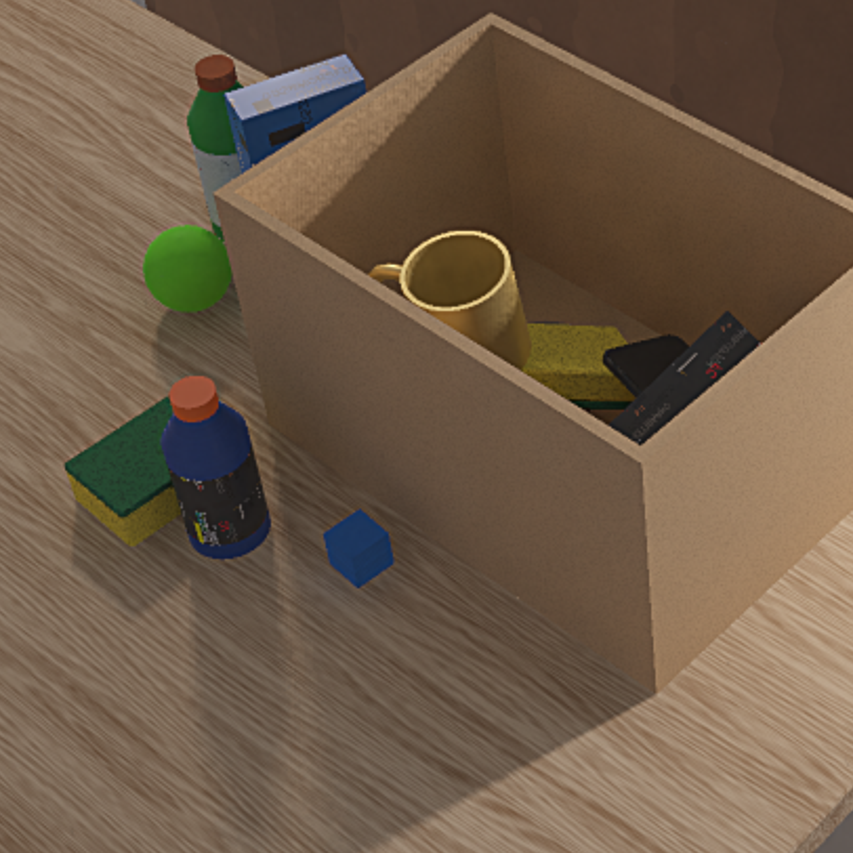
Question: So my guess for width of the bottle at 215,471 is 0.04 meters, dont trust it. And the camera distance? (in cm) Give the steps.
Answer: Physical size ≈ 5.5 cm
Edges: (171, 477), (253, 456)
Apparent size = sqrt((253 - 171)^2 + (477 - 456)^2) = 85 px
Focal length ≈ 2110 px
Depth = focal length * physical size / apparent size = 2110 * 5.5 / 85 = 136.5 cm
